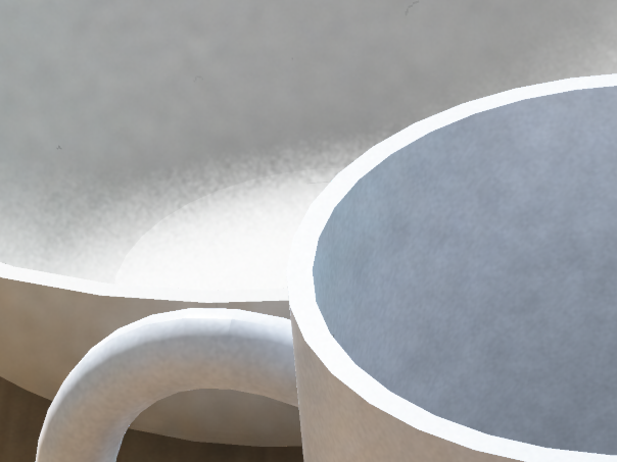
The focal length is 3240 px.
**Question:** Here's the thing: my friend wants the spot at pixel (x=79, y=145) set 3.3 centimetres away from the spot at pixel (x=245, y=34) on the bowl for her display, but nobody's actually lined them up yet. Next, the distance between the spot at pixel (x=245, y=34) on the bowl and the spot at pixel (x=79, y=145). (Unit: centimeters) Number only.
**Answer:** 4

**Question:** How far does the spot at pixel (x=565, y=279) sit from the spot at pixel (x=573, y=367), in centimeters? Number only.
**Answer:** 1.4

